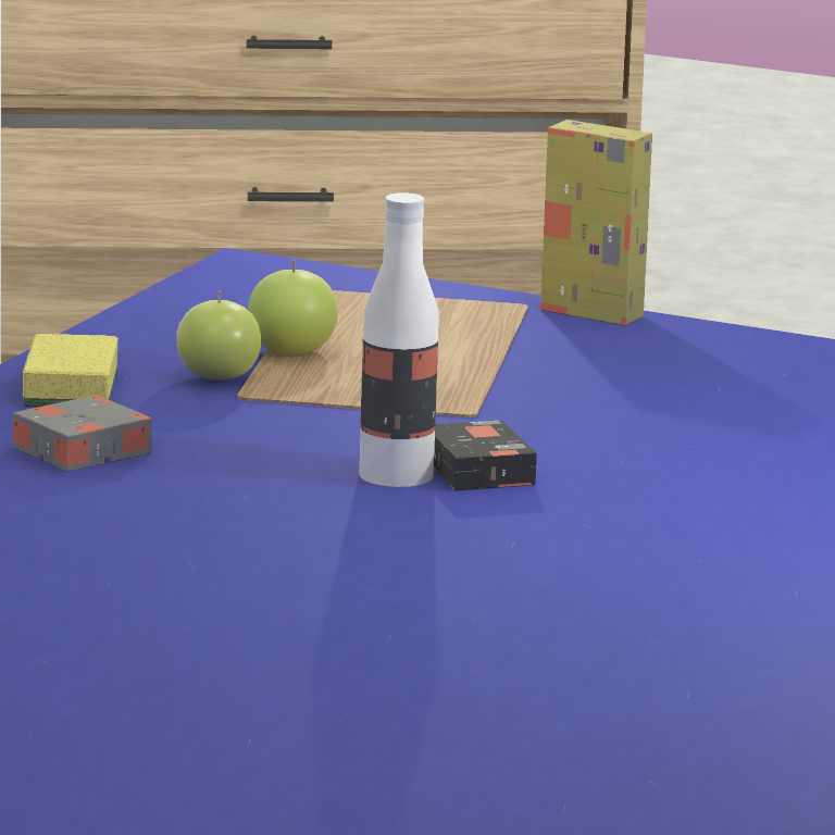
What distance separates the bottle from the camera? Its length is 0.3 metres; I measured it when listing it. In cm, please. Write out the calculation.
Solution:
True size = 30.0 cm (given)
Edges: (396, 486), (404, 194)
Apparent size = √((404 - 396)² + (486 - 194)²) = 292 px
Focal length ≈ 4180 px
Distance = focal length · true size / apparent size = 4180 · 30.0 / 292 = 429.5 cm
